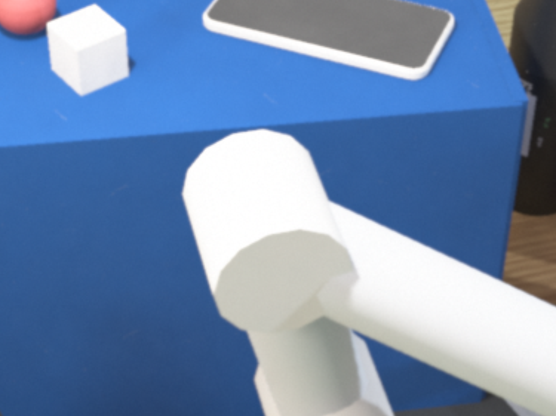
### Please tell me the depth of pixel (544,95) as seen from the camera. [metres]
1.255 m

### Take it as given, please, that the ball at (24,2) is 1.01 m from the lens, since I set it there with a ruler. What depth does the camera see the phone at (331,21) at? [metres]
1.041 m

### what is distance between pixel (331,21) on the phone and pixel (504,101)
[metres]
0.135 m

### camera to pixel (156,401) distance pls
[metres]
1.127 m

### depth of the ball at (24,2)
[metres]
1.01 m

